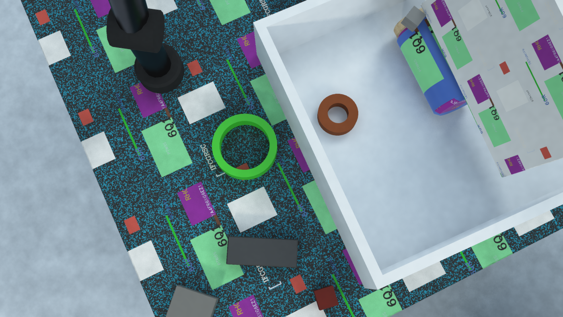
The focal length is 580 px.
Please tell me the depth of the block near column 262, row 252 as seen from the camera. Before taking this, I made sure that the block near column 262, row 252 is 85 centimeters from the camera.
85 centimeters, as you mentioned.
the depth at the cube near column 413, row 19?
83.6 centimeters from the camera.
